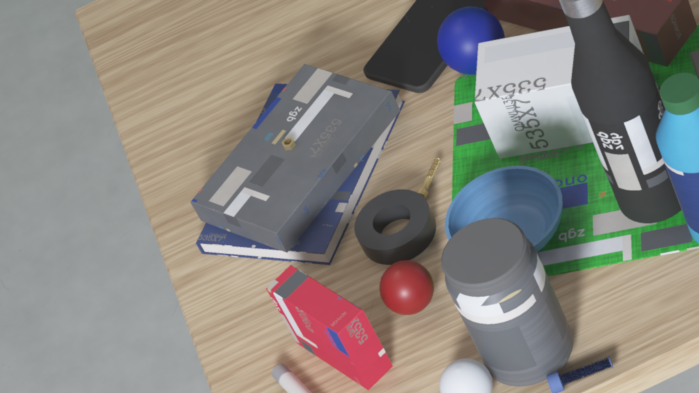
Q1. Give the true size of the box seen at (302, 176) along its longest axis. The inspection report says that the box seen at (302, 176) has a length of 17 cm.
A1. 17 cm

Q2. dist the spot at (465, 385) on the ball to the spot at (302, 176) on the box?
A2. 28 cm

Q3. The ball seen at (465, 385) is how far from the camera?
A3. 193 cm

